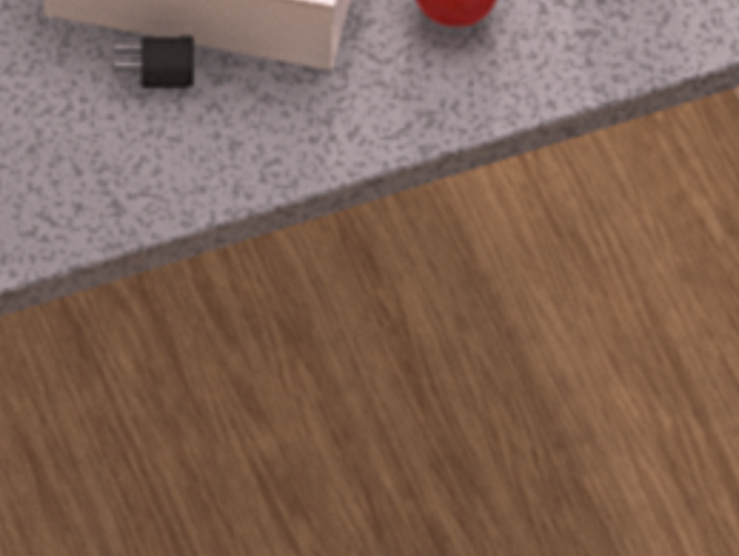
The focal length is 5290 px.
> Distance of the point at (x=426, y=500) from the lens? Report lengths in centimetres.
~445 cm
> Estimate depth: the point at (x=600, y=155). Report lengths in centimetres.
~465 cm
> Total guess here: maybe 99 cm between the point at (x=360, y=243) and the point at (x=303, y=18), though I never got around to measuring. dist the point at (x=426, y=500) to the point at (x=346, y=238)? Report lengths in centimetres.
~27 cm
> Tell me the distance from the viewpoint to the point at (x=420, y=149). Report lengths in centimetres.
~354 cm
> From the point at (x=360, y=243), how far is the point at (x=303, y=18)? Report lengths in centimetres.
~107 cm
